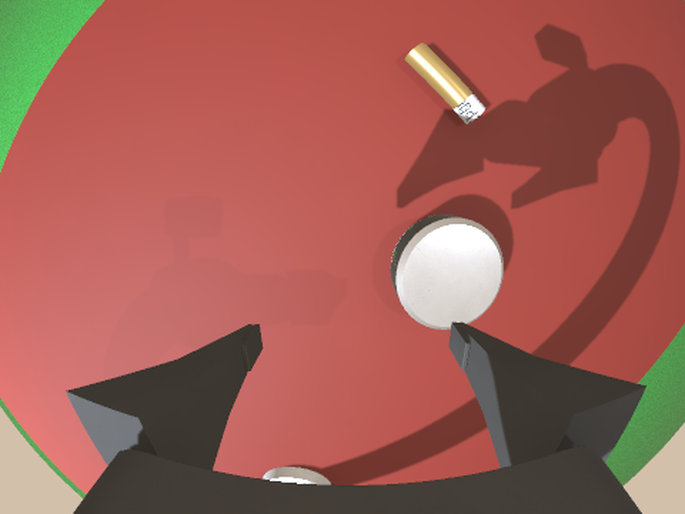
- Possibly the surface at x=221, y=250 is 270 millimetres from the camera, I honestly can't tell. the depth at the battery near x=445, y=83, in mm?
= 184
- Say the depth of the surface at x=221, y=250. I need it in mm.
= 234
